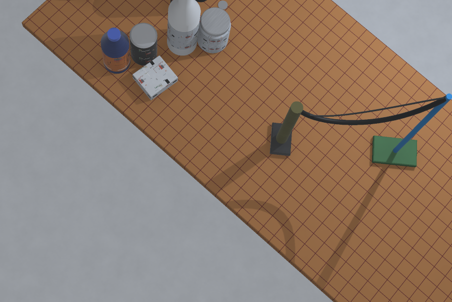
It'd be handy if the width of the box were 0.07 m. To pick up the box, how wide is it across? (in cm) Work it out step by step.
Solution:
Distance ≈ 210.0 cm
Opposite edges: (141, 87), (169, 67)
Size in pixels = sqrt((169 - 141)^2 + (87 - 67)^2) = 34 px
Focal length ≈ 850 px
True size = distance * size in pixels / focal length = 210.0 * 34 / 850 = 8.4 cm
